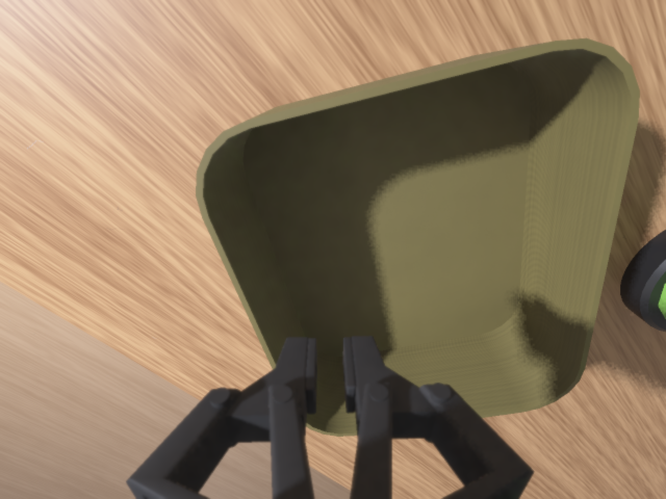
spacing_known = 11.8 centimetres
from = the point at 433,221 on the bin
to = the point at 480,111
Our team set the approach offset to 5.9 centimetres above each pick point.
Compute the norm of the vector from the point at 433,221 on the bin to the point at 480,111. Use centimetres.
11.8 centimetres
